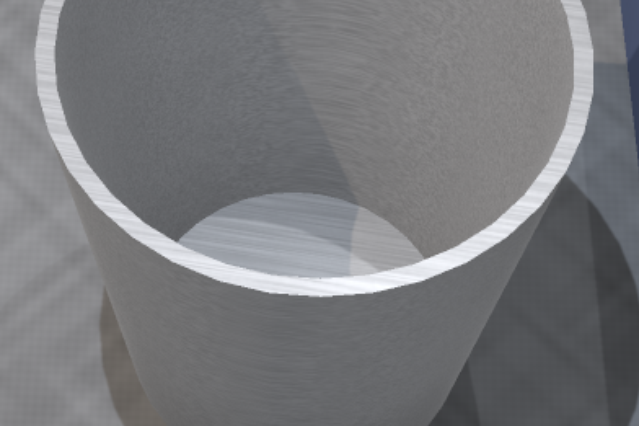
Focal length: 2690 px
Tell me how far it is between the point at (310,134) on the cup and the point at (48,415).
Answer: 7 cm
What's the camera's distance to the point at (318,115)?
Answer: 48.6 cm
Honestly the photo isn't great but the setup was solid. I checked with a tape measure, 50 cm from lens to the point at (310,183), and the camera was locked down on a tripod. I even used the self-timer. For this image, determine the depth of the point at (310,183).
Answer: 50 cm
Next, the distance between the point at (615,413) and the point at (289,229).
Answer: 6.8 cm
